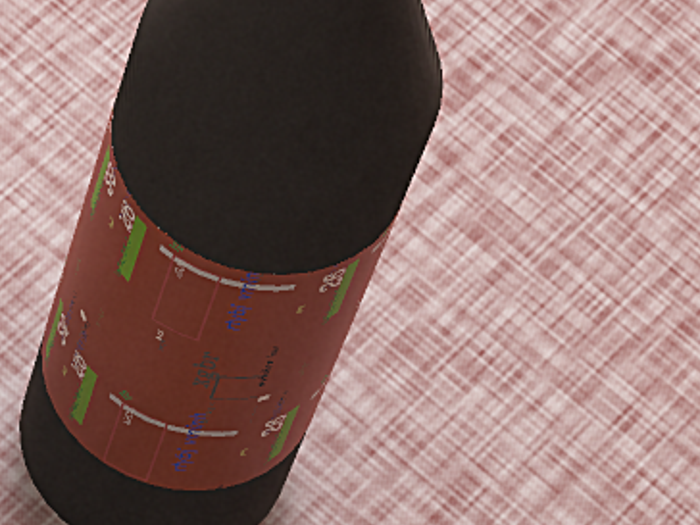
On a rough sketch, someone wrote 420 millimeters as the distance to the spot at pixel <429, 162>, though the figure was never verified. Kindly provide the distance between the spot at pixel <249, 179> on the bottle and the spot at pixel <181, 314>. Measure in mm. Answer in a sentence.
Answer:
The spot at pixel <249, 179> on the bottle and the spot at pixel <181, 314> are 65 millimeters apart.
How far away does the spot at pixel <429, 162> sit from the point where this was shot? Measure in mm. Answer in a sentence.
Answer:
In camera coordinates, the spot at pixel <429, 162> has a depth of 1287 millimeters.
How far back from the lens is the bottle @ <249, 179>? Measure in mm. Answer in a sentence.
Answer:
The bottle @ <249, 179> is at a depth of 1042 millimeters.
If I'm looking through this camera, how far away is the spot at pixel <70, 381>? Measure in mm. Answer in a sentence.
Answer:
The camera sees the spot at pixel <70, 381> at a depth of 1153 millimeters.
